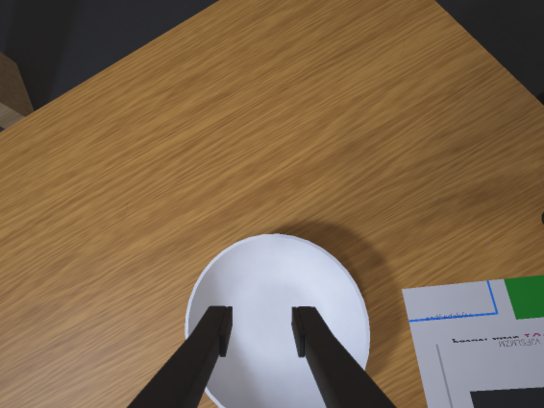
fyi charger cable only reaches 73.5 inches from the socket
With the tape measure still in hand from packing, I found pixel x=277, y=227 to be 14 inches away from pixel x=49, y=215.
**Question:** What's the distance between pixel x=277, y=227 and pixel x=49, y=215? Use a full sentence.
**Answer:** The Euclidean distance from pixel x=277, y=227 to pixel x=49, y=215 measures 14 inches.

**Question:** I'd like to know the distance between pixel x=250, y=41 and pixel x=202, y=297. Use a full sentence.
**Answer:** Measured point to point, pixel x=250, y=41 and pixel x=202, y=297 are 15.7 inches apart.

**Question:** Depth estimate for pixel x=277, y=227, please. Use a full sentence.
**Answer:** The distance from the camera to pixel x=277, y=227 is 15.3 inches.

